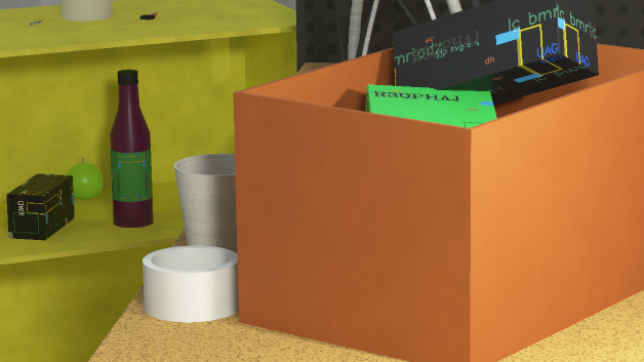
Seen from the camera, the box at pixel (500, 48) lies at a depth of 2.2 metres.
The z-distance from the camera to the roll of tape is 2.17 metres.
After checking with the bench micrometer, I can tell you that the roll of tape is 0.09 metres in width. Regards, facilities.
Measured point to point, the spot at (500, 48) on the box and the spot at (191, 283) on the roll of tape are 0.37 metres apart.
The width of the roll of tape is 0.09 metres.
